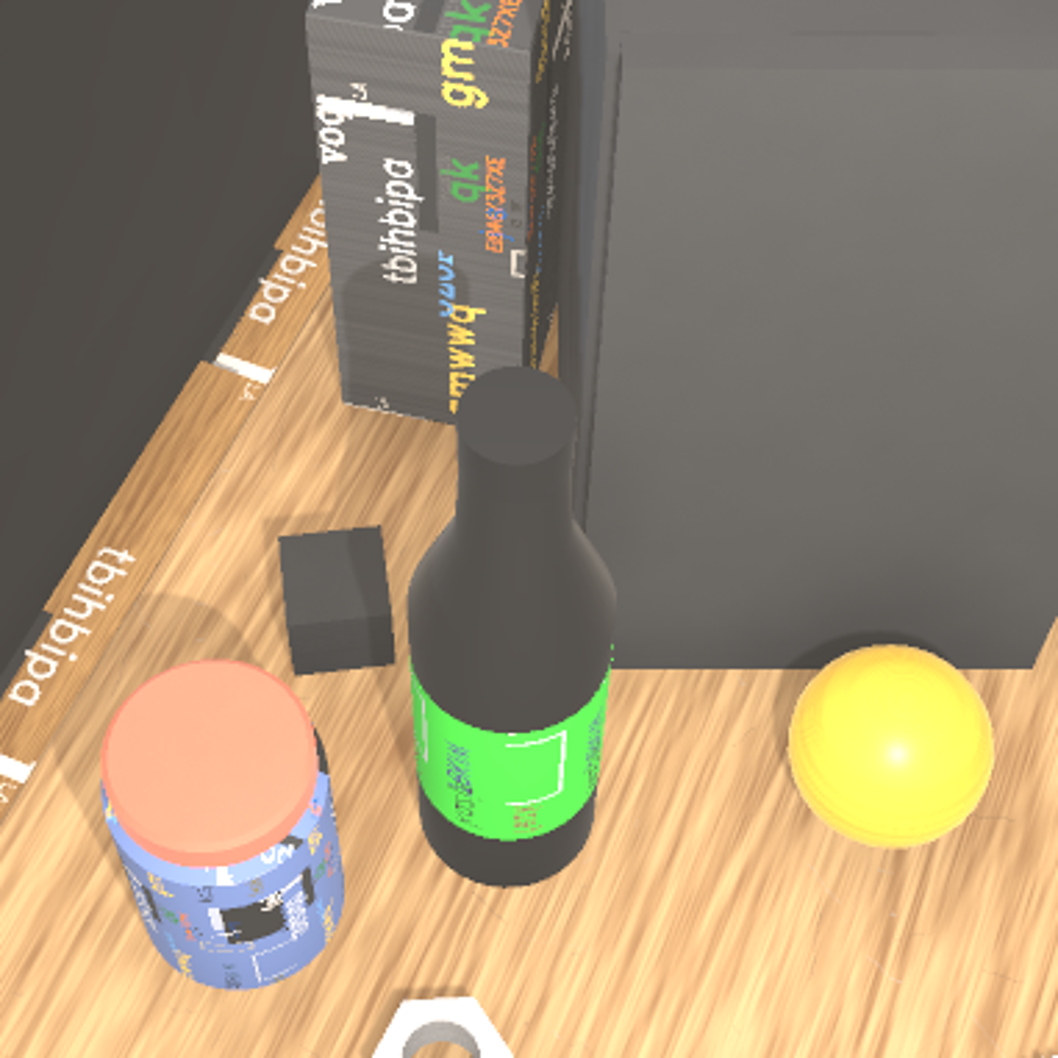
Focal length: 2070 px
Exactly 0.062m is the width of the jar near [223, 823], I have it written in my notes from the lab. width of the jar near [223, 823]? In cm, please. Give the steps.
True span ≈ 6.2 cm (as stated)
Answer: 6.2 cm
